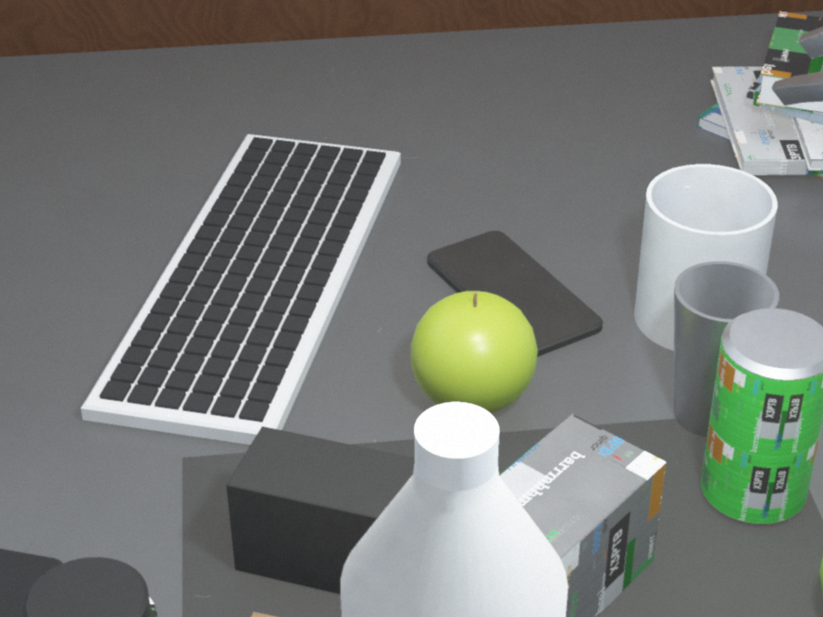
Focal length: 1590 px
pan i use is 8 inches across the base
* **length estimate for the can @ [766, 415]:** 5.2 inches
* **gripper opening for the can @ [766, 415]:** 2.5 inches
